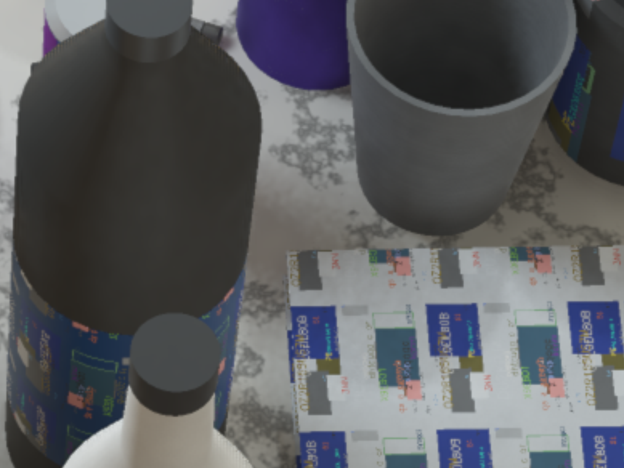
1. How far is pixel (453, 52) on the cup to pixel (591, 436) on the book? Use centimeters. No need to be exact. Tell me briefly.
Around 18 cm, point to point.
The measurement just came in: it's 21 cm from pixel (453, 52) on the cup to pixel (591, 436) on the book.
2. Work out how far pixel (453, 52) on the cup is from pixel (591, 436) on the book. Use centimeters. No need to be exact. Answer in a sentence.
The answer is 21 cm.
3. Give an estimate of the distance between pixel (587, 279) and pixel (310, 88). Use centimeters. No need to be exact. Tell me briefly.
18 cm
